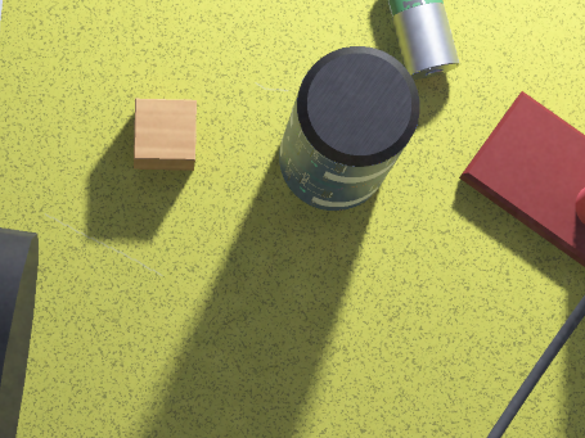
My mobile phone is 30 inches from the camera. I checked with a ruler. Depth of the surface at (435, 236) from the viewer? 42.8 inches
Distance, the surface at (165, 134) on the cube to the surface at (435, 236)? 5.6 inches
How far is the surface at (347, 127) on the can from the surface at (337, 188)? 2.6 inches
